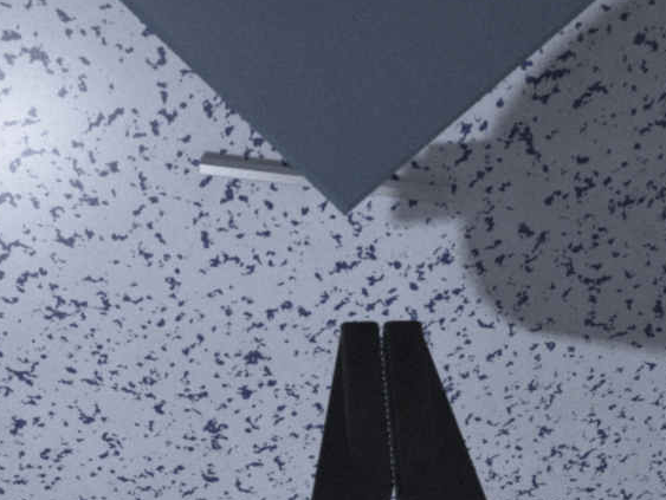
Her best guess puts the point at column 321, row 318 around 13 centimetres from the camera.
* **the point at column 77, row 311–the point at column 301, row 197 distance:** 6 centimetres
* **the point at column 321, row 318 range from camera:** 16 centimetres
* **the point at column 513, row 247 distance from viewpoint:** 16 centimetres
